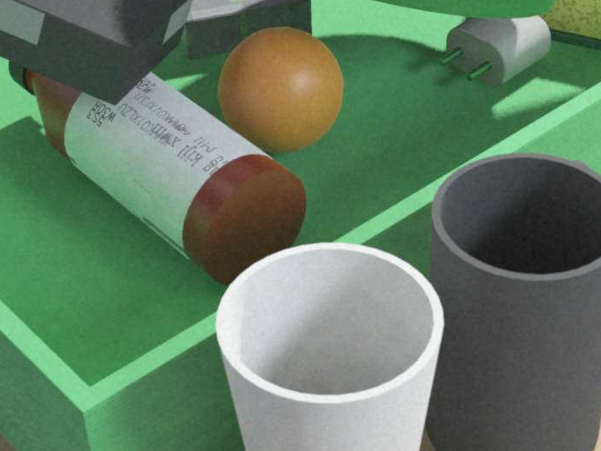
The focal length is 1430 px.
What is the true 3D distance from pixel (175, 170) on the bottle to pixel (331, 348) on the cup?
13.1 centimetres
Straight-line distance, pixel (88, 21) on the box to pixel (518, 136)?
19.3 centimetres
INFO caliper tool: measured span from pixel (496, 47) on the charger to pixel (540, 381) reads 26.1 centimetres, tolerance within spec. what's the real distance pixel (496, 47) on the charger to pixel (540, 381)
26.1 centimetres
